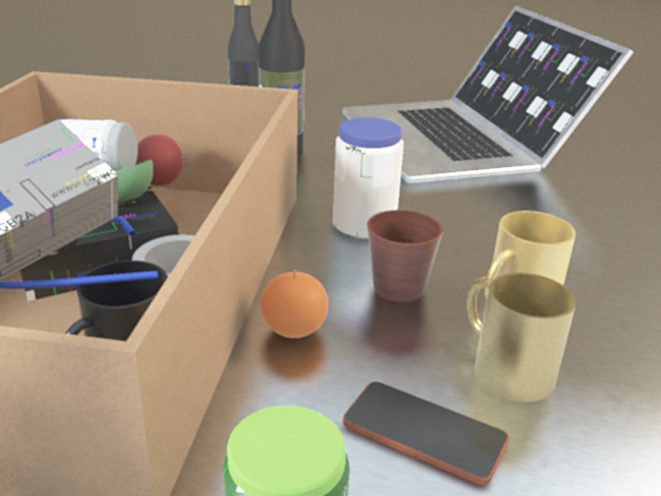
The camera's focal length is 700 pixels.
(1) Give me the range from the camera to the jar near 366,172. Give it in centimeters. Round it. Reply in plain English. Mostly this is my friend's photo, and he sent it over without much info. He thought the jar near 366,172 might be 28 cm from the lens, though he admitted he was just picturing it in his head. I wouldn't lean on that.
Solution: It's roughly 90 cm from the lens.
